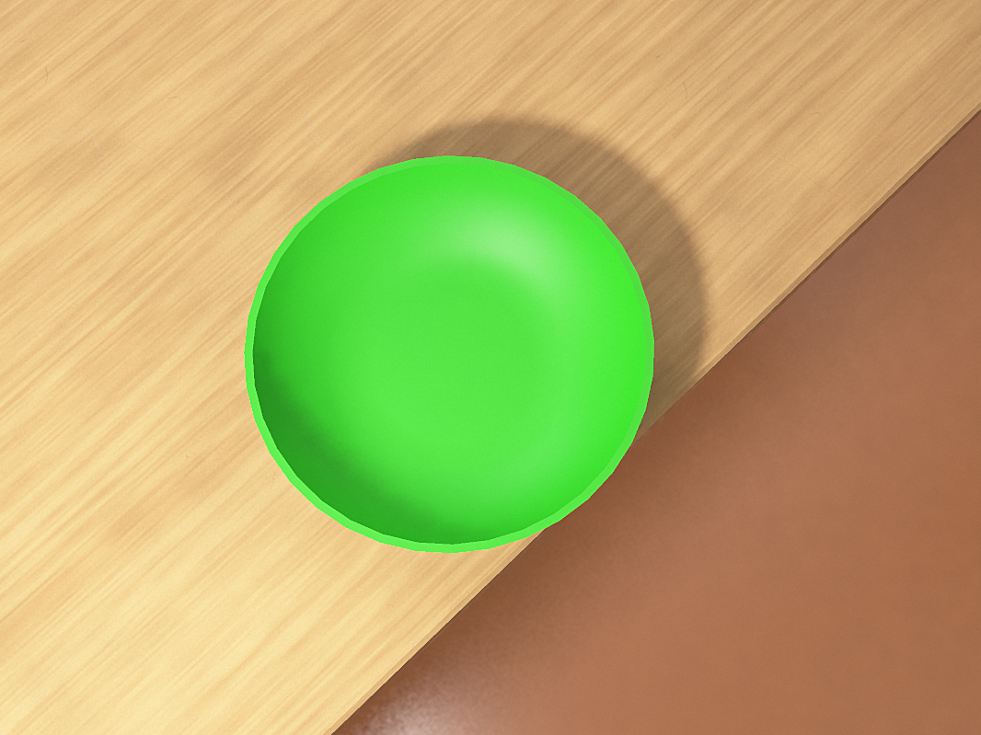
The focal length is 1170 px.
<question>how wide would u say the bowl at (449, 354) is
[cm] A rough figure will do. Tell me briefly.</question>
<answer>Close to 15 cm.</answer>
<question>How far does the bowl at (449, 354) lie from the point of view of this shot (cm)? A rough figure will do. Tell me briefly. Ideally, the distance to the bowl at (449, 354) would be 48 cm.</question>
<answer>45 cm or so.</answer>
